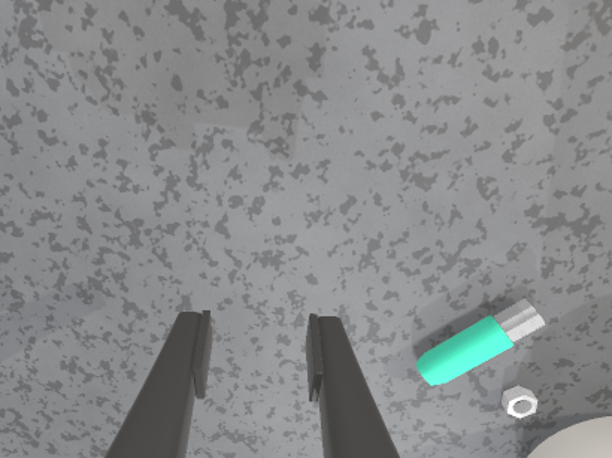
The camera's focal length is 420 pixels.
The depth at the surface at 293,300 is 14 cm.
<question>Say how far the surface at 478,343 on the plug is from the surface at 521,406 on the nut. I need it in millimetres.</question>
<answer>I get 40 mm.</answer>
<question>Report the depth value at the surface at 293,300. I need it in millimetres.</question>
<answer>Depth: 140 mm.</answer>
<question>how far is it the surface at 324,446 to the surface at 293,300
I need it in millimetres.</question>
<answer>I get 73 mm.</answer>
